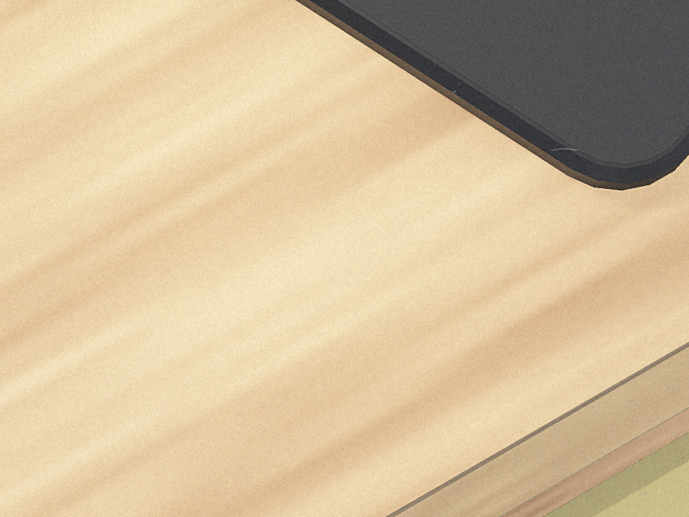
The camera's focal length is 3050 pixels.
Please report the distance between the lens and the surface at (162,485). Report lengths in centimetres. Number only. 35.2
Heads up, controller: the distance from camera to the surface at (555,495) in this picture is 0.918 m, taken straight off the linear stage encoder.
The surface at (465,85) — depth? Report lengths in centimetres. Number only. 35
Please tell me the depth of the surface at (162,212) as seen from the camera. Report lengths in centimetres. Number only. 35.6
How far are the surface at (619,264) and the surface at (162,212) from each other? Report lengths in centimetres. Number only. 5.4
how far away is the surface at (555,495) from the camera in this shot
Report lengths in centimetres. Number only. 91.8
